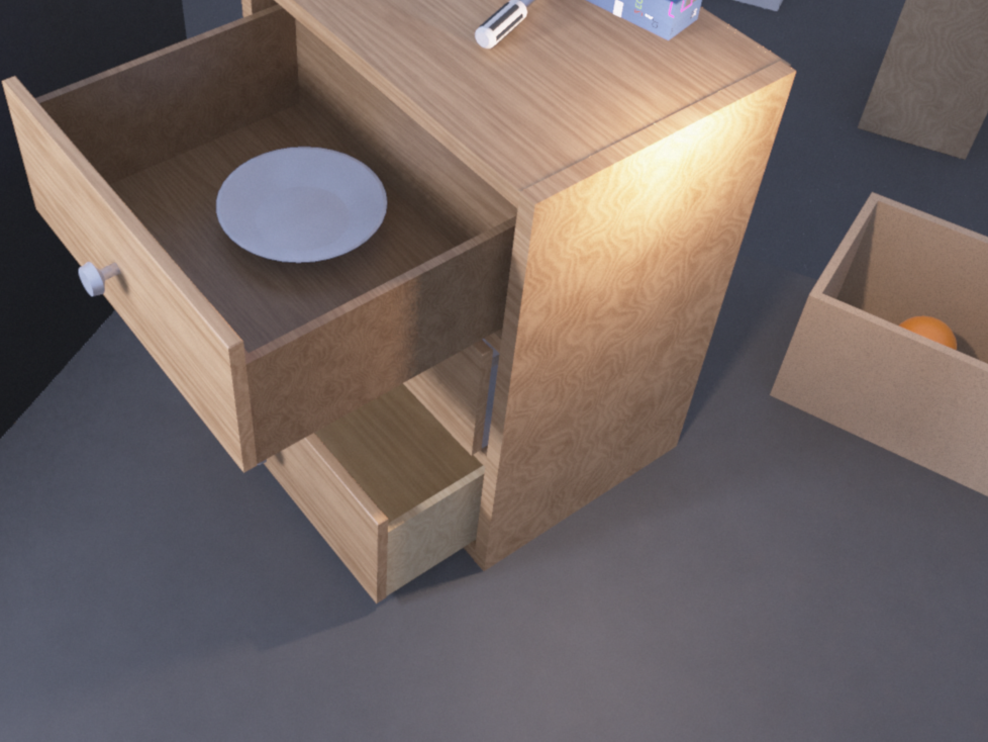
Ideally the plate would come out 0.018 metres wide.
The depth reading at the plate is 1.132 metres.
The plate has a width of 0.153 metres.
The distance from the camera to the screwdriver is 1.025 metres.
